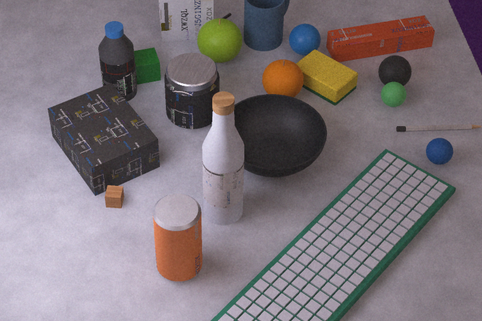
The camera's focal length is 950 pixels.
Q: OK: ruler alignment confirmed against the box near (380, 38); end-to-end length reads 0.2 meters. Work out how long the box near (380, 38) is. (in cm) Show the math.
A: True size = 20.0 cm, as given
Answer: 20.0 cm
